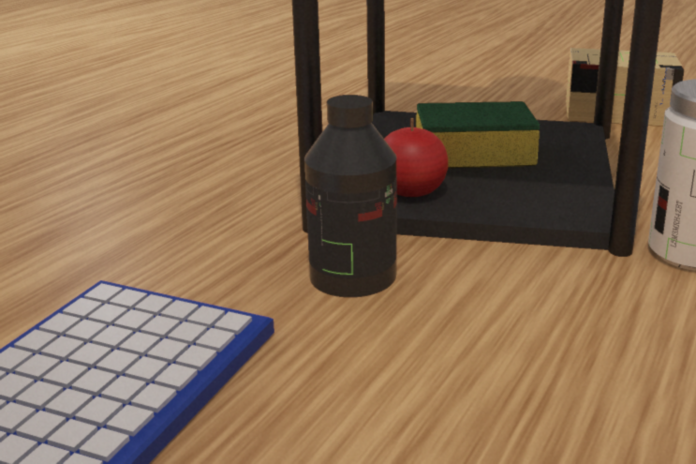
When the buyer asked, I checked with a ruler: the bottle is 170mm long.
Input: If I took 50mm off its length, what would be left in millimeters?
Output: 120mm
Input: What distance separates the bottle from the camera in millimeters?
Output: approximately 668mm
